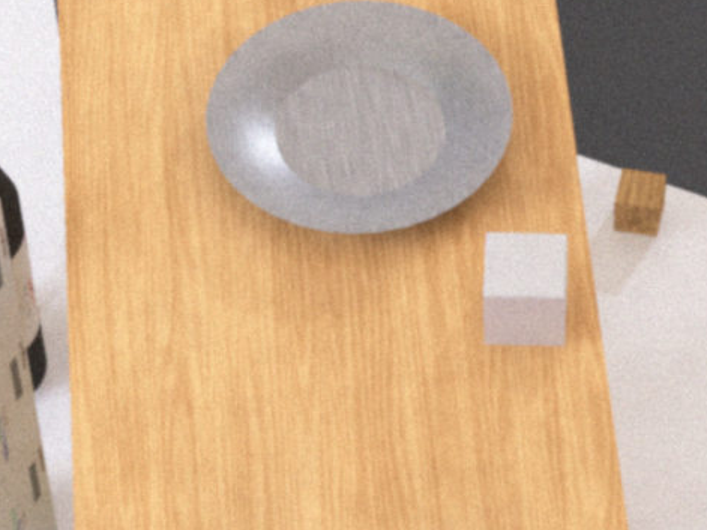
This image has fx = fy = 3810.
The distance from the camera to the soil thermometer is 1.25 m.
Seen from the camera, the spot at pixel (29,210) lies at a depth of 2.15 m.
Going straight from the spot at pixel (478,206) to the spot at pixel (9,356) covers 0.24 m.
